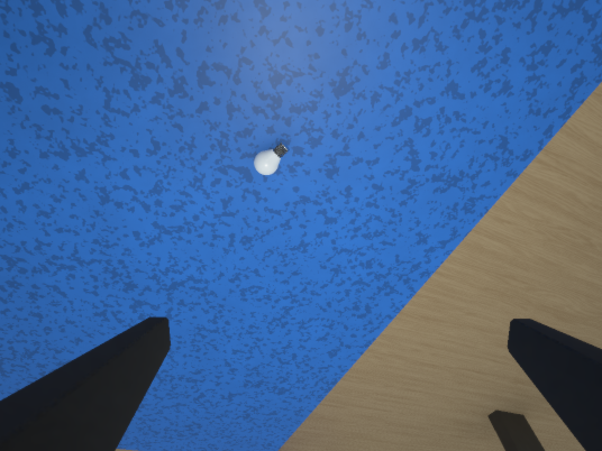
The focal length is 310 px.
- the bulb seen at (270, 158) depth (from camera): 30 cm
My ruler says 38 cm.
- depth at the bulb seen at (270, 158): 38 cm
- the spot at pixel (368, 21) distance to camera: 32.2 cm
